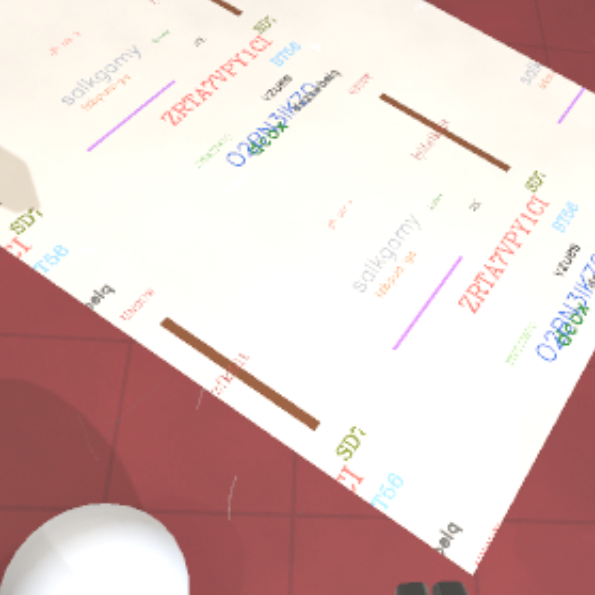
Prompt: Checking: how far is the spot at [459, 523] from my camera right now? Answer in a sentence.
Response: The distance from the camera to the spot at [459, 523] is 0.2 m.

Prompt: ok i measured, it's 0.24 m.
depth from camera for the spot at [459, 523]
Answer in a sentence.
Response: The camera is separated from the spot at [459, 523] by 0.24 m.

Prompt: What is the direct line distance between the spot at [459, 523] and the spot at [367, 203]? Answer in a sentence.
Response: A straight line from the spot at [459, 523] to the spot at [367, 203] would be 0.14 m long.

